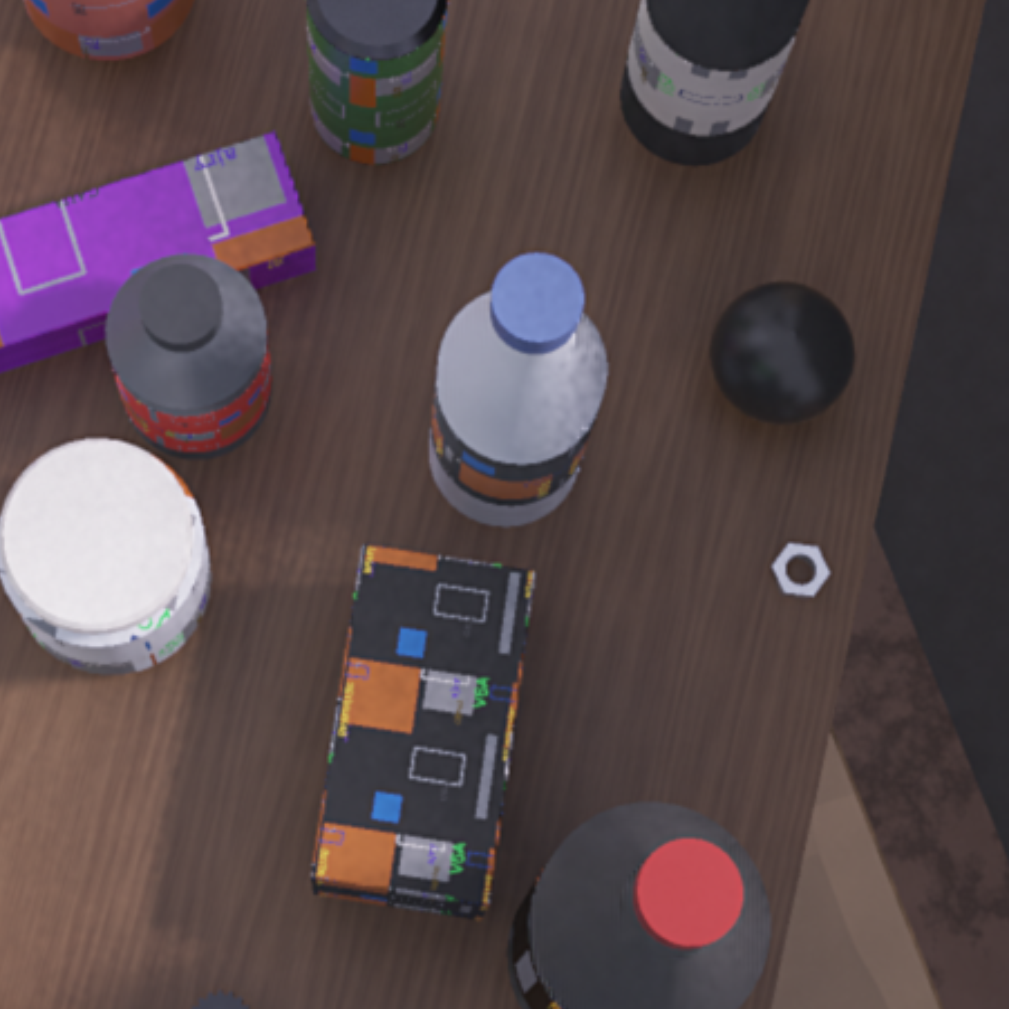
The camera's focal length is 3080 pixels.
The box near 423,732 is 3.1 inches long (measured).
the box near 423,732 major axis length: 3.1 inches.
